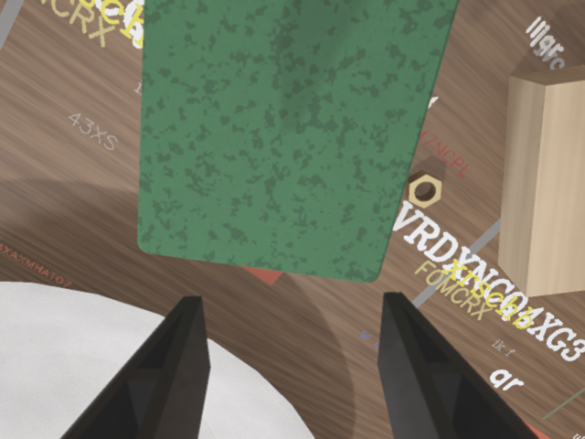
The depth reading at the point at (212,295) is 6 in.
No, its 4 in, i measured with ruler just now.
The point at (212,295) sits 4 in from the camera.
